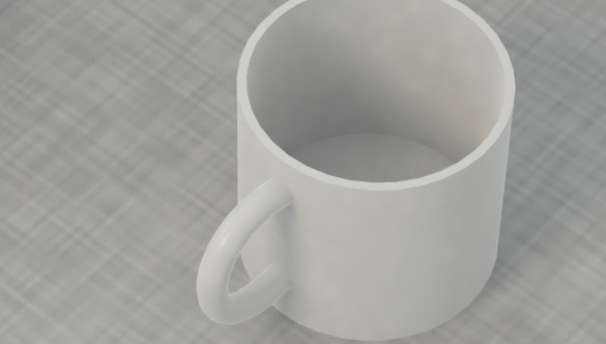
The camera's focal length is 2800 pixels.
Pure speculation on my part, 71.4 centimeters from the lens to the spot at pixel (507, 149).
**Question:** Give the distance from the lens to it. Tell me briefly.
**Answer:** Estimated at 90 centimeters.

